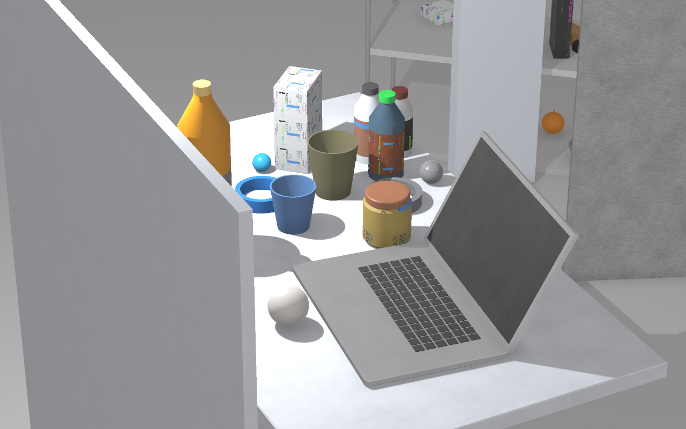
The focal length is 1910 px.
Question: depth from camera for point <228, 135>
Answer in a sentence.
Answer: I'd say 3.2 m.

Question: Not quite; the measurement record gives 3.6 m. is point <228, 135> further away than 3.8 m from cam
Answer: Nope

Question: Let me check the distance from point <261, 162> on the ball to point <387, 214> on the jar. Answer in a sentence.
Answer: It comes to 0.4 m.

